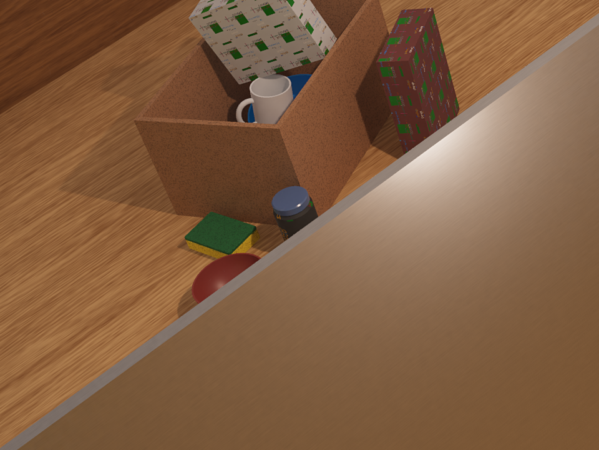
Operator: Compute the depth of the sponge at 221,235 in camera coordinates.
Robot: around 2.27 metres
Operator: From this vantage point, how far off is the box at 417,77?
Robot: around 2.2 metres
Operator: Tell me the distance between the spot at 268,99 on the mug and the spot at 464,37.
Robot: around 0.47 metres
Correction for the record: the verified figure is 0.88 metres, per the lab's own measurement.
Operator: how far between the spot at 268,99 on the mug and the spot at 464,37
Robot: 0.88 metres
